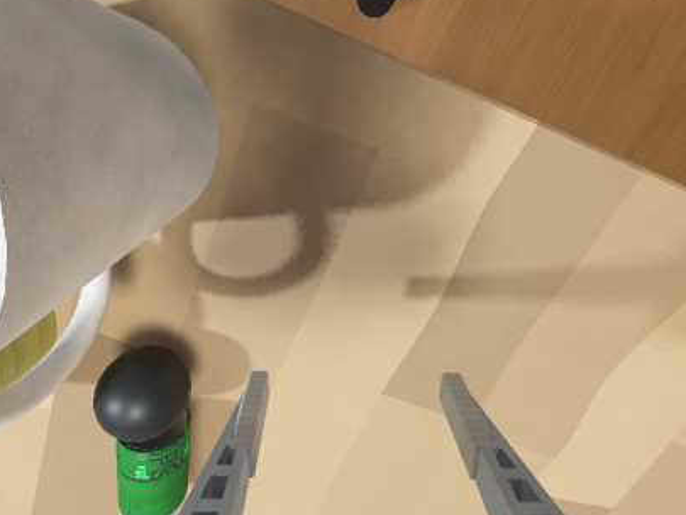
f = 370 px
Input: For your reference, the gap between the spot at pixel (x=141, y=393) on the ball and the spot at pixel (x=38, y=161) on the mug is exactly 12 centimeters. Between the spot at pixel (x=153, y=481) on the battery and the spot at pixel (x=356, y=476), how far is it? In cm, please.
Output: 10.5cm.
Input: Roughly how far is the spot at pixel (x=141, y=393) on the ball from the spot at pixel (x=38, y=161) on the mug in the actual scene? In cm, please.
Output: 12cm.
